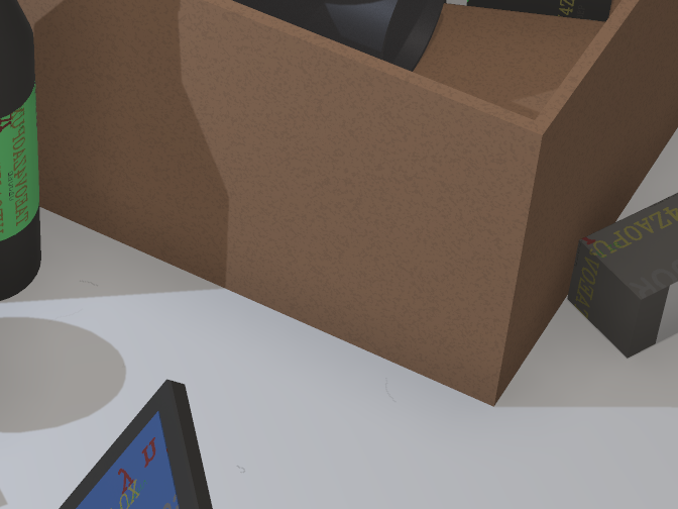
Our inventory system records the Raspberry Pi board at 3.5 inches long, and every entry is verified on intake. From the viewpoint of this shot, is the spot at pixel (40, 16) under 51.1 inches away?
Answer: yes
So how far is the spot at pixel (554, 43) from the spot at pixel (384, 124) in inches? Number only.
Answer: 11.1
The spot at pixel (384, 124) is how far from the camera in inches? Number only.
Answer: 39.7
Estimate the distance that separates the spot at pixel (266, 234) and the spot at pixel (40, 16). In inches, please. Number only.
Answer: 5.6
